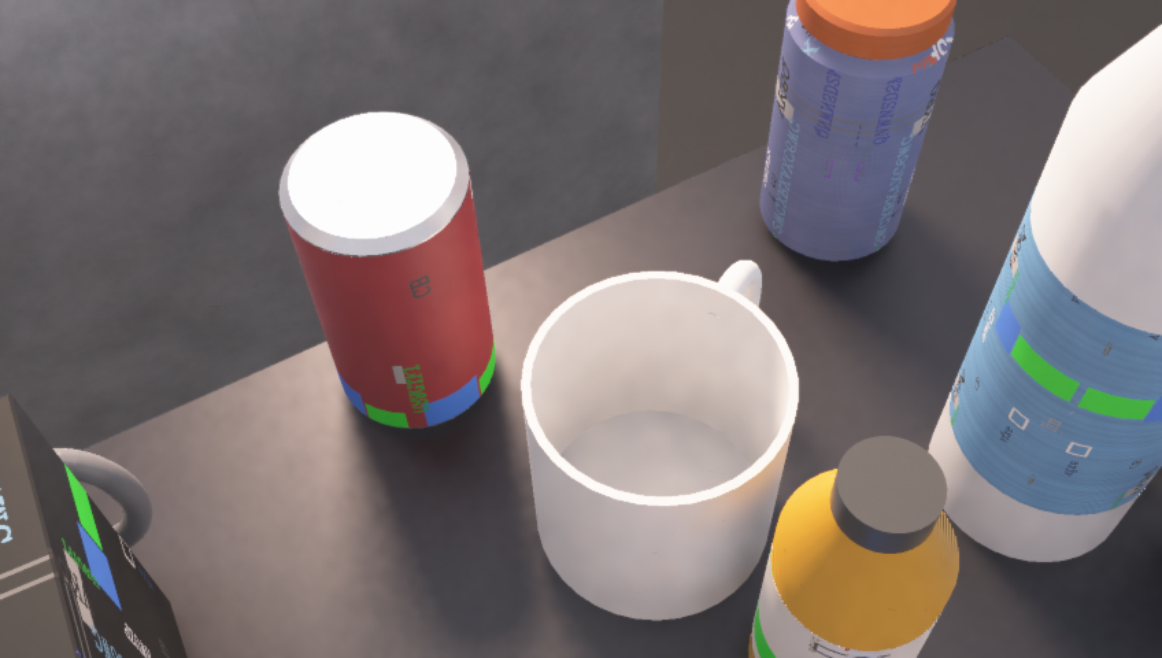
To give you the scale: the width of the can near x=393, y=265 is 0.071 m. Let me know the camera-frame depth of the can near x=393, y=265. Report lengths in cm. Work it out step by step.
Actual size = 7.1 cm, as given
Edges: (312, 298), (479, 242)
Size in the image = sqrt((479 - 312)^2 + (298 - 242)^2) = 176 px
Focal length ≈ 1230 px
Depth = focal length * actual size / size in the image = 1230 * 7.1 / 176 = 49.6 cm
